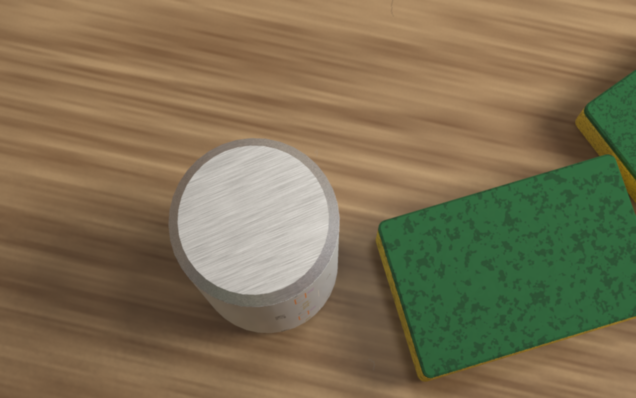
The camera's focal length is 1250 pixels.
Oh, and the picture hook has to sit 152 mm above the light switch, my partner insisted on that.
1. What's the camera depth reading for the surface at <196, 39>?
Around 621 mm.
